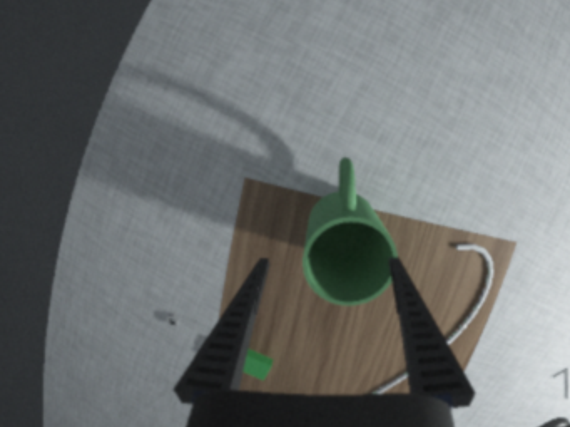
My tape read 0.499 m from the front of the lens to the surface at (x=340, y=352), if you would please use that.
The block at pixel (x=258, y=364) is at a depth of 0.496 m.
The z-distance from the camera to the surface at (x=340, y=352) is 0.499 m.
